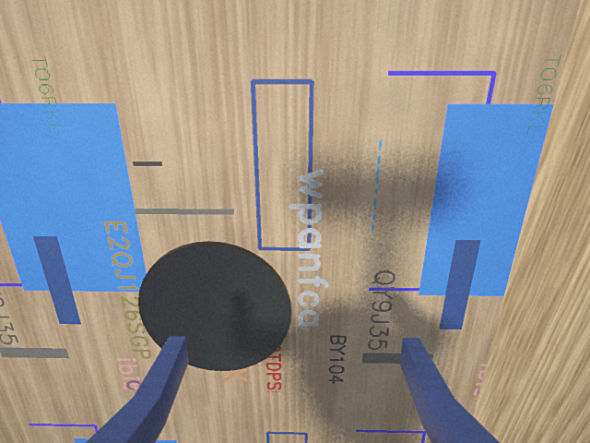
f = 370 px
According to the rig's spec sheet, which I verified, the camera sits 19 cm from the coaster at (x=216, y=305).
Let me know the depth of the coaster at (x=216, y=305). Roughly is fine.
19 cm

